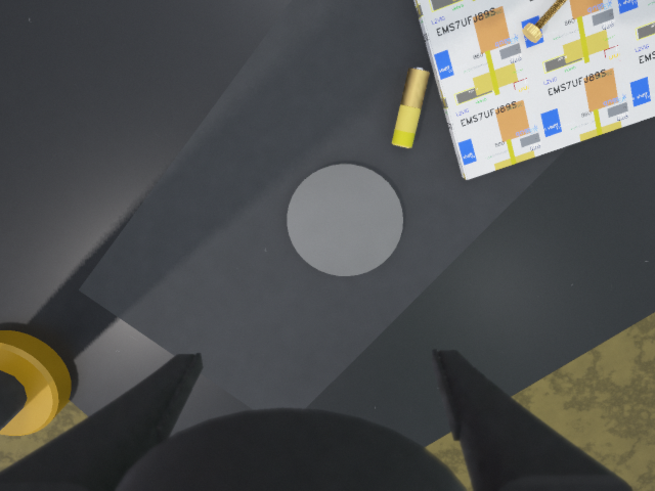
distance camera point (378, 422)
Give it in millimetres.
Approx. 396 mm.

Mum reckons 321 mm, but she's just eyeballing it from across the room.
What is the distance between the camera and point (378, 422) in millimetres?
Approx. 396 mm.

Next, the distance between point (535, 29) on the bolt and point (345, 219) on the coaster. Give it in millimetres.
Approx. 171 mm.

